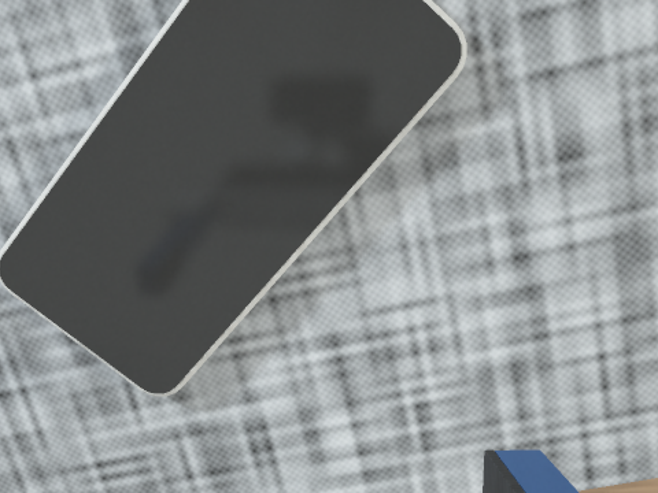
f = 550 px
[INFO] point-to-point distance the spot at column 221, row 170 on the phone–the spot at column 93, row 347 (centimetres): 7.5
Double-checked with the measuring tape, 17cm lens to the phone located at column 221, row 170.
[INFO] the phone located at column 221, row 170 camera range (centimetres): 17
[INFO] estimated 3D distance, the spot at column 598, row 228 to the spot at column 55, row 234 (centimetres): 17.6
